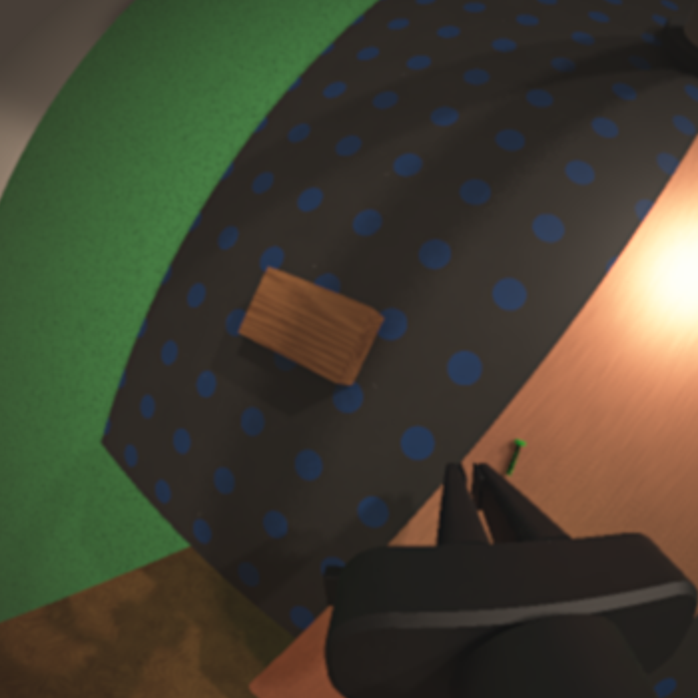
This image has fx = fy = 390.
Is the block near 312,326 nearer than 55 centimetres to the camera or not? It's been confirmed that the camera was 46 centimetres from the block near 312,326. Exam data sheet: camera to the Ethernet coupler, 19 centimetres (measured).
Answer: yes
